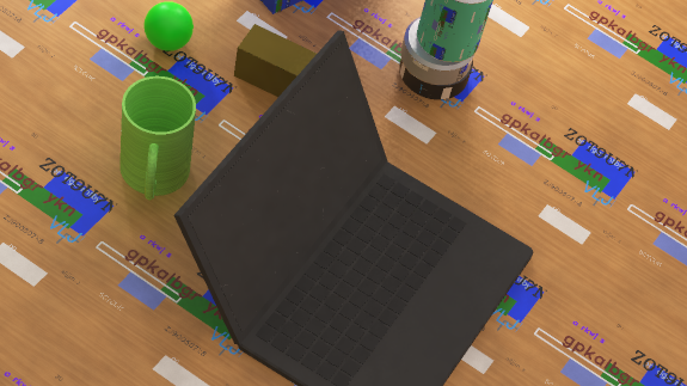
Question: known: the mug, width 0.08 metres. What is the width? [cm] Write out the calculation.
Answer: Real size = 8.0 cm, as given
Answer: 8.0 cm
